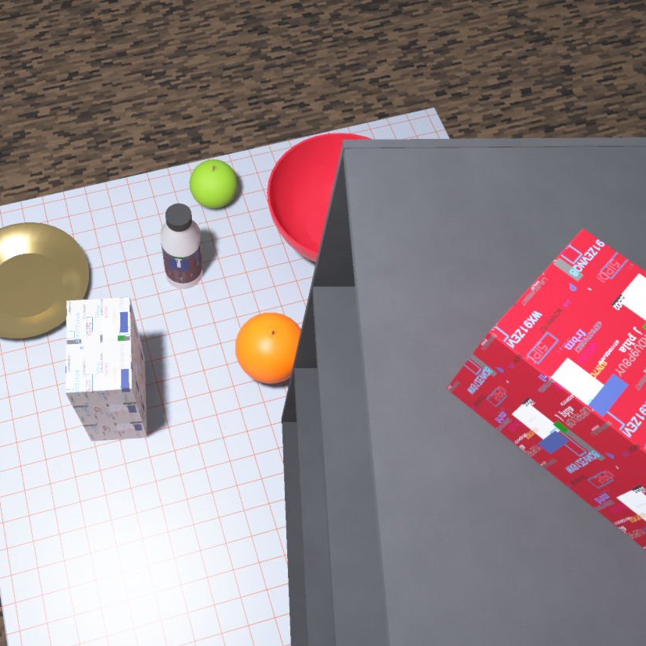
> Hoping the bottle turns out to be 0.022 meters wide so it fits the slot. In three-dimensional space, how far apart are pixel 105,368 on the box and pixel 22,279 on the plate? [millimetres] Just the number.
285
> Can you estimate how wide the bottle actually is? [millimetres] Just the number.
46
